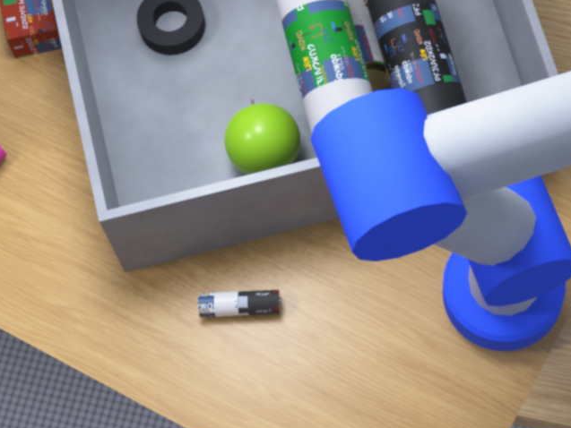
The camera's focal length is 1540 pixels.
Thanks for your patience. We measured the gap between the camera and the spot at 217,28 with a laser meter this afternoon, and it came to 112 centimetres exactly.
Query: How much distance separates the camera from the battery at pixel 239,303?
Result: The depth is 102 centimetres.
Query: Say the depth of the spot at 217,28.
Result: From what you told me, 112 centimetres.
